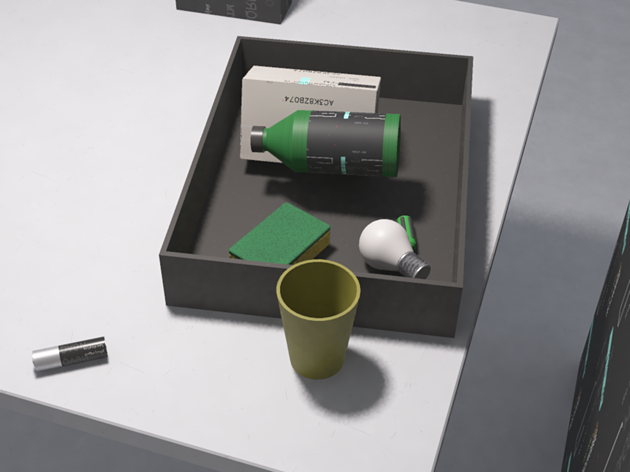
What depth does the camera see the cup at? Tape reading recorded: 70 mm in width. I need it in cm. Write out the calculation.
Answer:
Actual size = 7.0 cm (your figure)
Opposite edges: (279, 310), (352, 327)
Size in the image = √((352 − 279)² + (327 − 310)²) = 75 px
Focal length ≈ 990 px
Depth = focal length × actual size / size in the image = 990 × 7.0 / 75 = 92.4 cm
